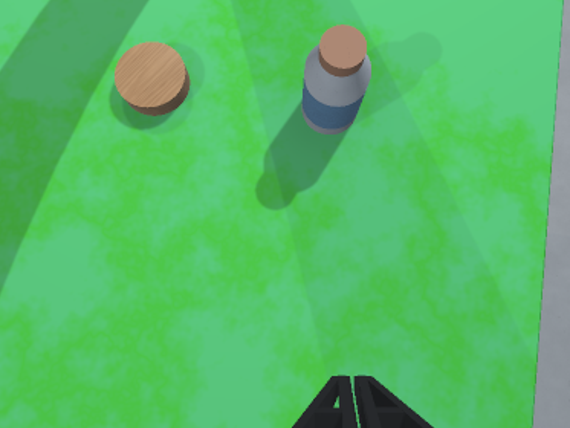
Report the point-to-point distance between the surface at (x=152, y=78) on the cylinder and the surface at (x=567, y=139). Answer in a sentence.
The Euclidean distance from the surface at (x=152, y=78) on the cylinder to the surface at (x=567, y=139) measures 44.1 inches.
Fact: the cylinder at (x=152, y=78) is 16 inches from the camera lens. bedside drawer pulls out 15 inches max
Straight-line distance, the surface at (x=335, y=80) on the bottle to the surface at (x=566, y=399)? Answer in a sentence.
From the surface at (x=335, y=80) on the bottle to the surface at (x=566, y=399) it is 42.6 inches.
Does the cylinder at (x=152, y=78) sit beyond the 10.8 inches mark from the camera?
Yes.
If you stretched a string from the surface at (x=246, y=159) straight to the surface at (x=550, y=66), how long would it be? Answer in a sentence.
The straight-line distance between the surface at (x=246, y=159) and the surface at (x=550, y=66) is 10.7 inches.
